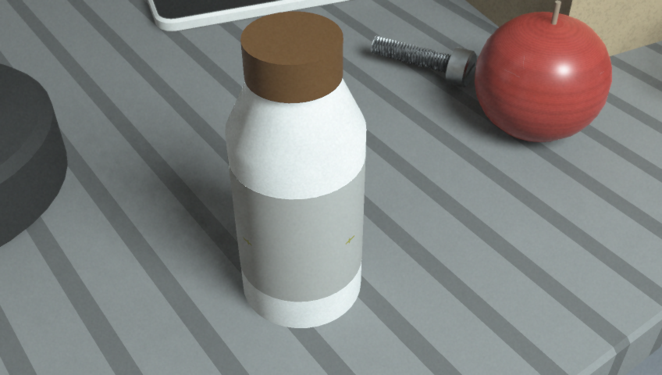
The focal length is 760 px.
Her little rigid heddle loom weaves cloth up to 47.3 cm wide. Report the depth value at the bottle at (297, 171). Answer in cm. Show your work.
Real size ≈ 4.3 cm
Edges: (229, 169), (364, 169)
Size in the image = 364 - 229 = 135 px
Depth = focal length × real size / size in the image = 760 × 4.3 / 135 = 24.2 cm
